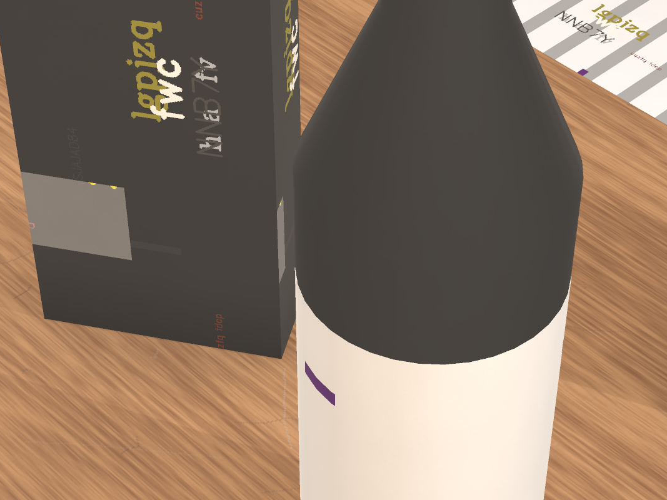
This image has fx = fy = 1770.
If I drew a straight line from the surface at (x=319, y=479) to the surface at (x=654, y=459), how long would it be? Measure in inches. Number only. 6.5
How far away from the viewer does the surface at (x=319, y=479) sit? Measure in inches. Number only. 20.4
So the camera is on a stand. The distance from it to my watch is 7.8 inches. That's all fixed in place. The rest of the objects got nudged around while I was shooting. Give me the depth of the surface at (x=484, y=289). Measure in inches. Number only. 17.5
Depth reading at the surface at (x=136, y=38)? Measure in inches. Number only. 22.7
